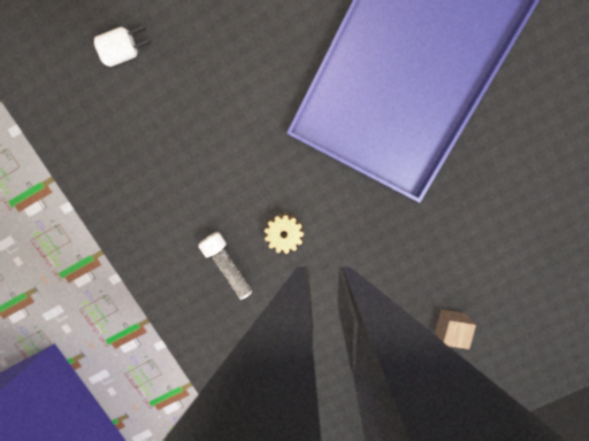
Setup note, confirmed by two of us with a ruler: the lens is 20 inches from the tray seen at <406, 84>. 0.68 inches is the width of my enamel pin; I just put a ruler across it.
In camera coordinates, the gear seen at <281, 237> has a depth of 21 inches.
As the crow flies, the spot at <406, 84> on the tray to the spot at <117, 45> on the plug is 13.7 inches.
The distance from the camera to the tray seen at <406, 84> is 20 inches.
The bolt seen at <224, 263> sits 21.4 inches from the camera.
